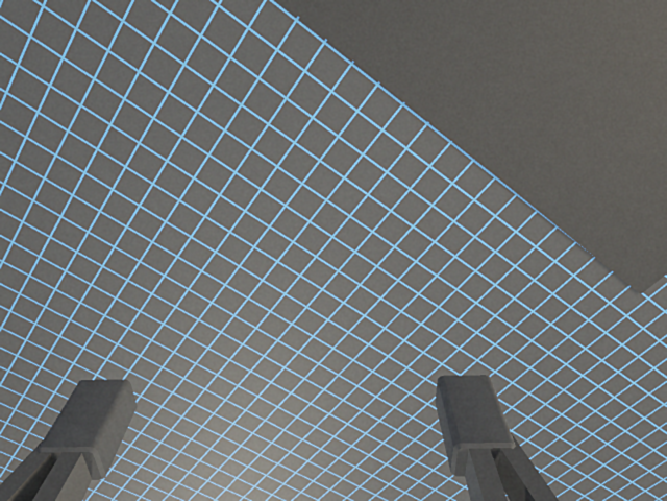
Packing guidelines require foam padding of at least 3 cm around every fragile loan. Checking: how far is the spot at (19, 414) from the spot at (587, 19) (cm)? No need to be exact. approximately 27 cm
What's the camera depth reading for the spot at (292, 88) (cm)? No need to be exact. approximately 17 cm
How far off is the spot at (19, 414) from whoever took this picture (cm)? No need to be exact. approximately 24 cm
